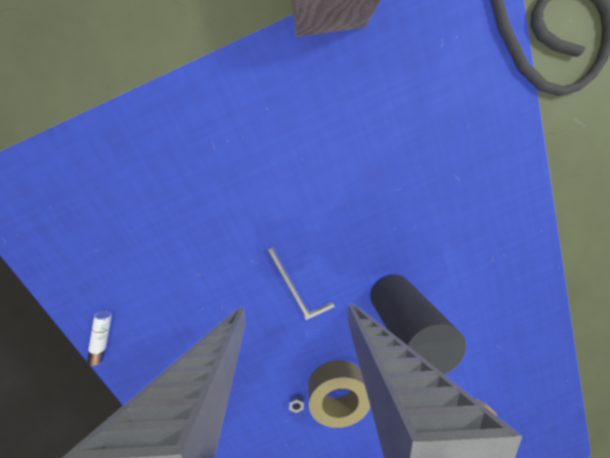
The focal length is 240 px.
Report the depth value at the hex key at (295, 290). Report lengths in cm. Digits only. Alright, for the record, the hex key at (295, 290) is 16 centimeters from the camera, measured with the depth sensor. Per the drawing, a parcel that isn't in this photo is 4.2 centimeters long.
16
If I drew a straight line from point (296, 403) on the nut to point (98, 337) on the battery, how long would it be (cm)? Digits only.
14.4
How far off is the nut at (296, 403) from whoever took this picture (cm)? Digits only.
18.8
